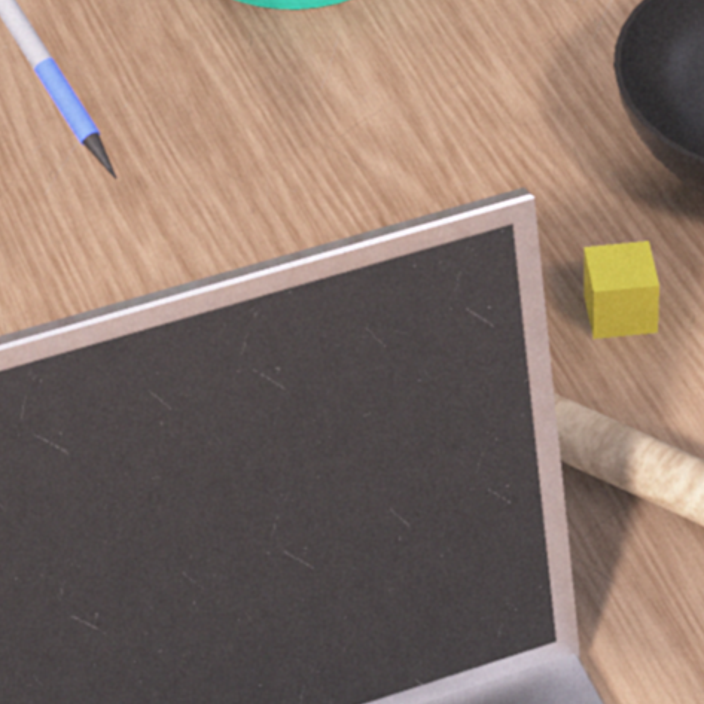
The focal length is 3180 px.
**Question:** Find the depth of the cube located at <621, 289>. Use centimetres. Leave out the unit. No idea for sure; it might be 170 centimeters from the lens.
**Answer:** 135

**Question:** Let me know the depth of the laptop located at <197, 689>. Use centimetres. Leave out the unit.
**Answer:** 117.5

